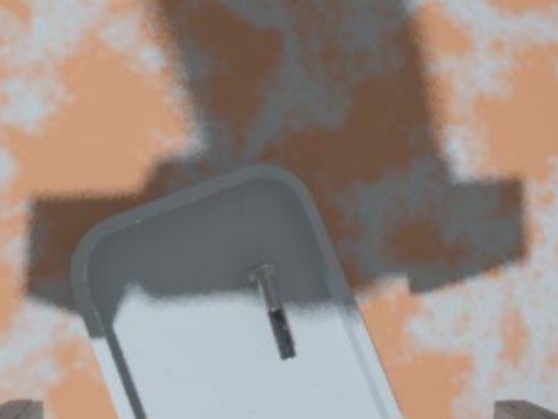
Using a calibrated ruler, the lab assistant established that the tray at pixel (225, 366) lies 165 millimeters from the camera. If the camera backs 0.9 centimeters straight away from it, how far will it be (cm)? That would be 17.4 centimeters.
